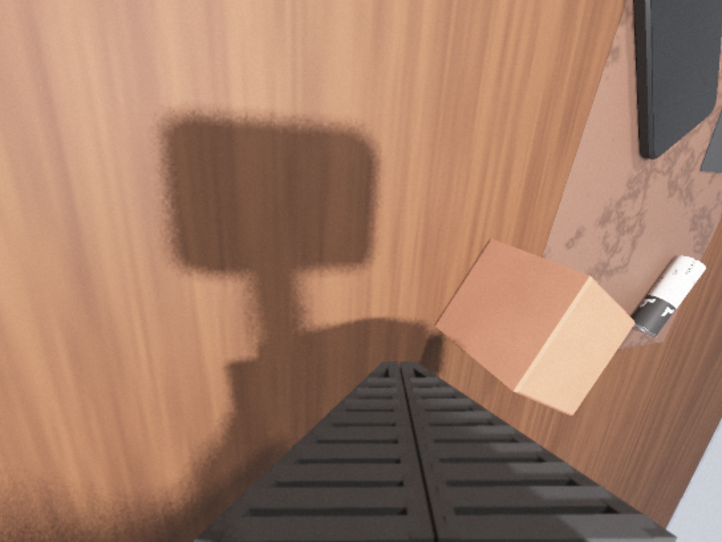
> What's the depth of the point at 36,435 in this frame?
12.8 centimeters.
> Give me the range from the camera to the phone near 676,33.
17.7 centimeters.
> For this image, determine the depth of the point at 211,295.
13.5 centimeters.
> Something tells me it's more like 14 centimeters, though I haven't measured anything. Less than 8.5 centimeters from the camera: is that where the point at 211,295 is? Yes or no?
No.
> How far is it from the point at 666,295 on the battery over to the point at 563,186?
16.6 centimeters.
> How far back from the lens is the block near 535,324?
14.7 centimeters.
